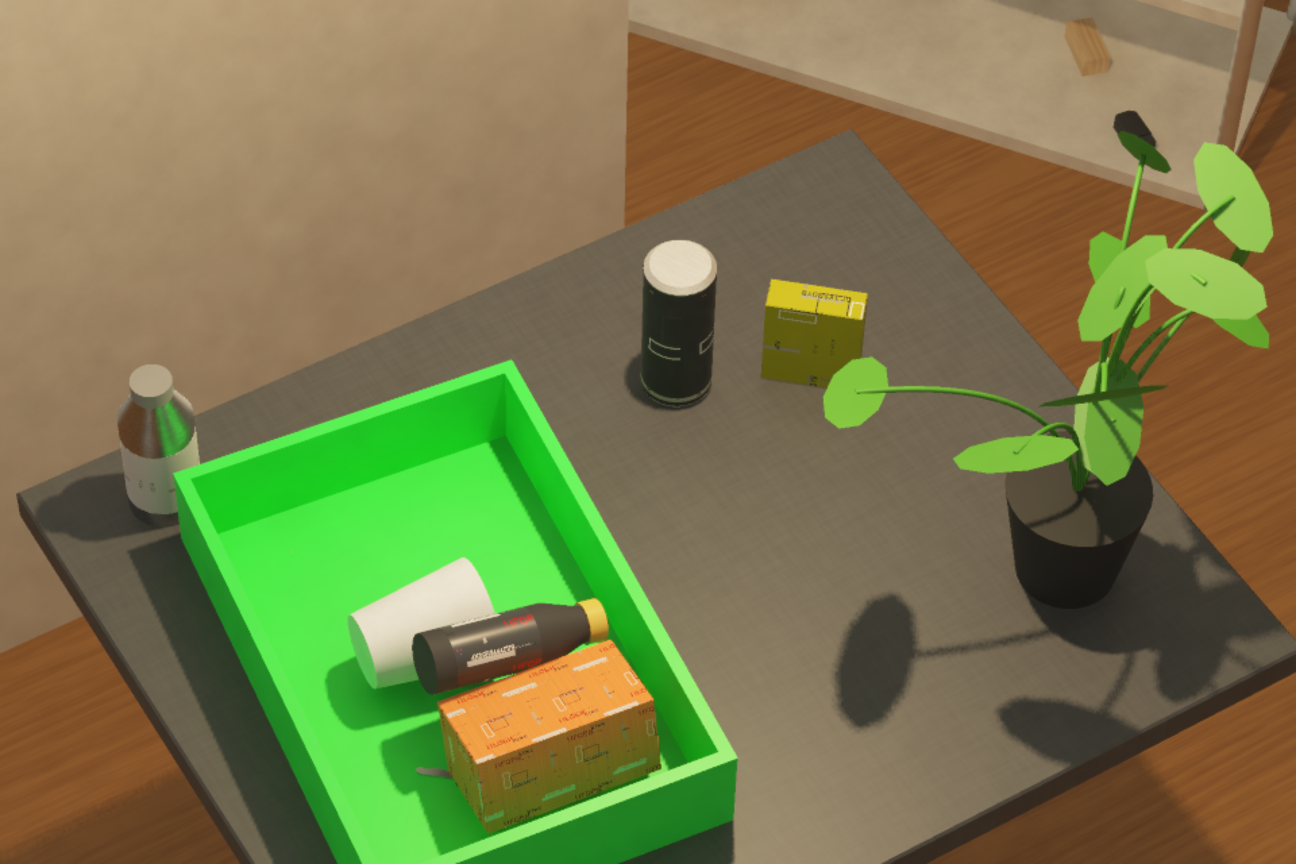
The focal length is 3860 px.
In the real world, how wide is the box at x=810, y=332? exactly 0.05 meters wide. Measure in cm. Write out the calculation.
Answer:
Physical span ≈ 5.0 cm (from the question)
So the width is 5.0 cm.
